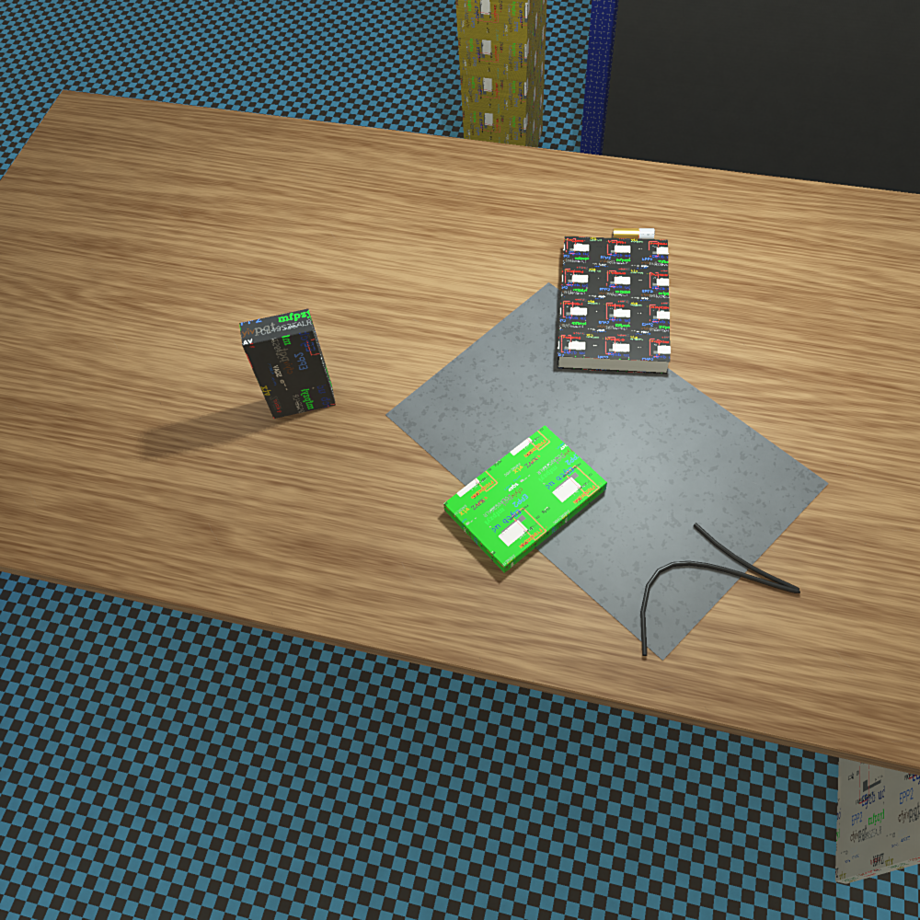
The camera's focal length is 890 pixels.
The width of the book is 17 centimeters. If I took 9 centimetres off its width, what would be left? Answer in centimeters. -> 8 centimetres
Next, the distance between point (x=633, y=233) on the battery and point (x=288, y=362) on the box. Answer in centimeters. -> 64 centimetres
